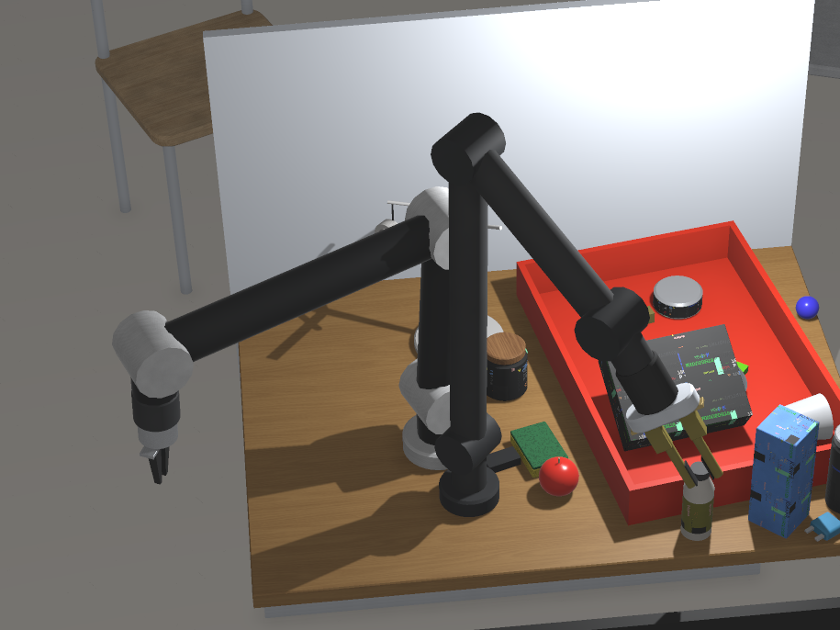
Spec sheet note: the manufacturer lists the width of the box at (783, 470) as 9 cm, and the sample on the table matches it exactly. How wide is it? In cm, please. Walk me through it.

Physical span = 9.0 cm, as given
No estimate is needed, so the answer is 9.0 cm.
